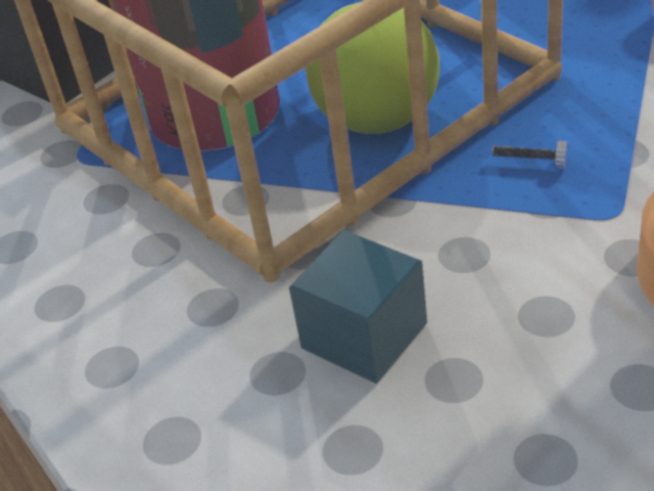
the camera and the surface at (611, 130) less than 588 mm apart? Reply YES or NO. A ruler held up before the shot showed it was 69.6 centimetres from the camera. NO
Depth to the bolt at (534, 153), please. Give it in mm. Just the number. 671
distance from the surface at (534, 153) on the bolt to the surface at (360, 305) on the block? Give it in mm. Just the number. 192
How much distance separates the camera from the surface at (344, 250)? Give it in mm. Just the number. 572
